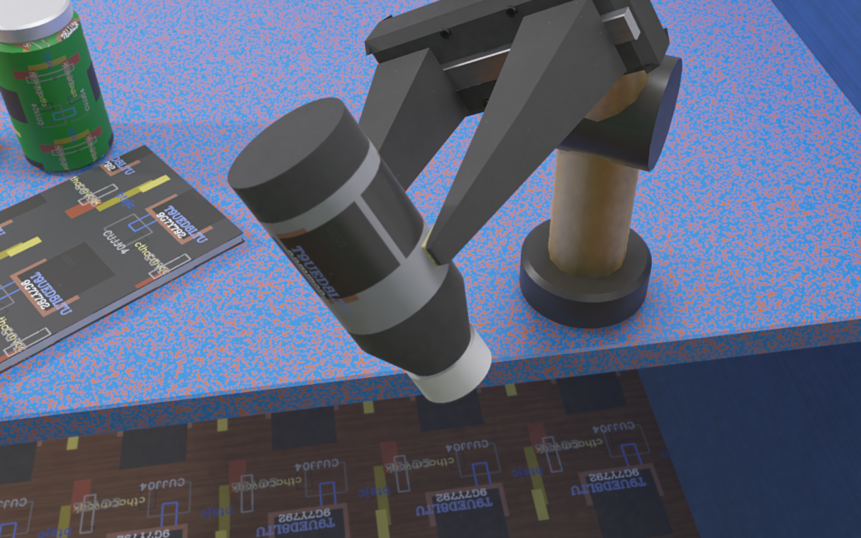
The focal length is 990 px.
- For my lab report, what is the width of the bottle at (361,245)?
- approximately 0.043 metres
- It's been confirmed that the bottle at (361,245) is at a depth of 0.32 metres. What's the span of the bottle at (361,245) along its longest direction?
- approximately 0.119 metres
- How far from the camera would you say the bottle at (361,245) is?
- 0.32 metres
